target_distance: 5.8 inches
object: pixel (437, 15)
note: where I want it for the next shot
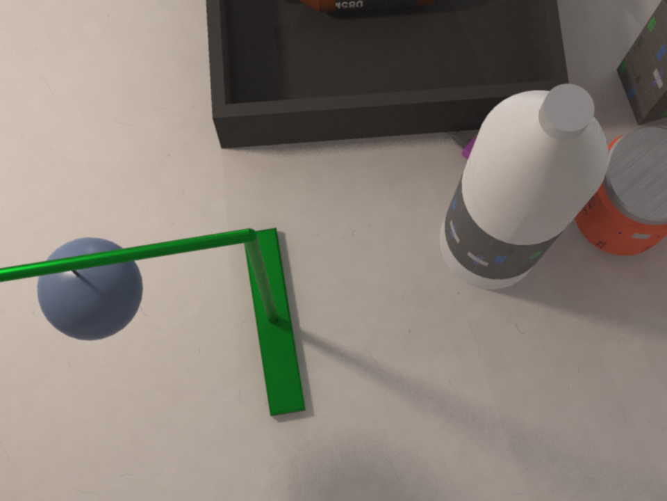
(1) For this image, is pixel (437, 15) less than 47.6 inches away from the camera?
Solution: yes
